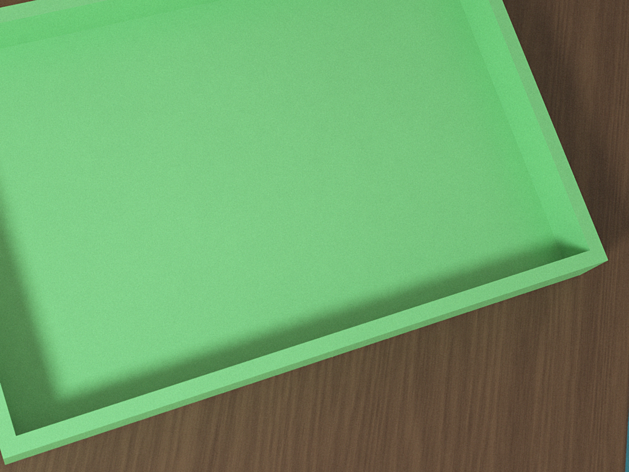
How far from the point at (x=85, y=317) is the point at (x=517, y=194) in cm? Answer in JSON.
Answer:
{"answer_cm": 22.5}
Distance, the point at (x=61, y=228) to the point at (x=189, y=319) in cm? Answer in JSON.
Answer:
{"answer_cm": 7.2}
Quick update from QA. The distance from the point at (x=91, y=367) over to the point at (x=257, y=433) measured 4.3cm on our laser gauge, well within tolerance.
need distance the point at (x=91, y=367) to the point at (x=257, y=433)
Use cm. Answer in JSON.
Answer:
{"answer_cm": 4.3}
